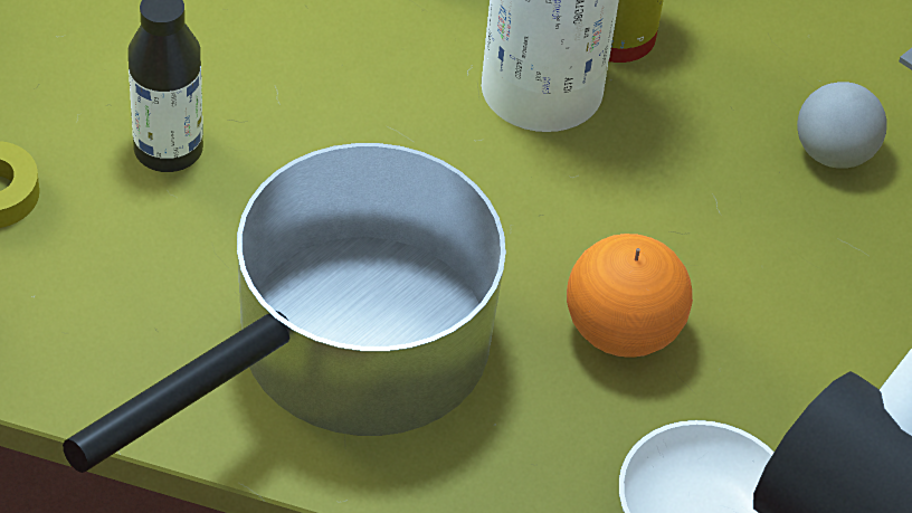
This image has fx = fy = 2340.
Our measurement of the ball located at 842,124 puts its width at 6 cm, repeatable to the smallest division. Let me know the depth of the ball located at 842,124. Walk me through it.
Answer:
Actual size ≈ 6.0 cm (from the question)
Edge pixels: (802, 144), (881, 105)
Size in pixels = sqrt((881 - 802)^2 + (144 - 105)^2) = 88 px
Depth = focal length * actual size / size in pixels = 2340 * 6.0 / 88 = 159.5 cm
